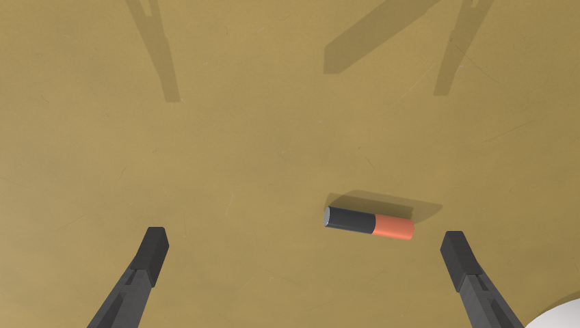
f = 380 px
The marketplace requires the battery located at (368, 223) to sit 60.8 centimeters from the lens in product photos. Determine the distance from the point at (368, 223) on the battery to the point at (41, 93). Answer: 15.2 centimeters
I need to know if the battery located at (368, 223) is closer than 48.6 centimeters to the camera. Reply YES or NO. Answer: YES
